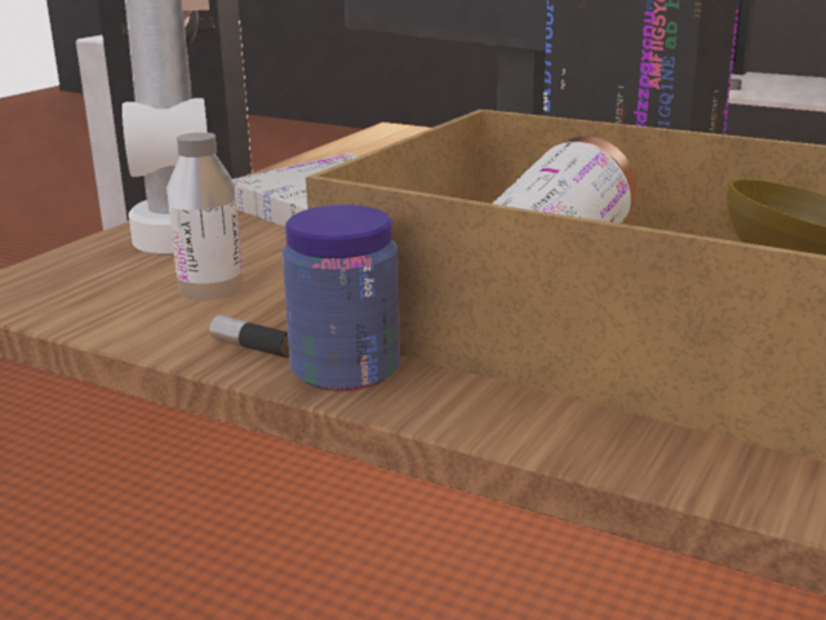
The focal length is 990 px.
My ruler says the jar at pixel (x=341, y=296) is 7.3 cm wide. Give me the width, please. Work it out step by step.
Physical size ≈ 7.3 cm (given)
No estimate is needed, so the answer is 7.3 cm.
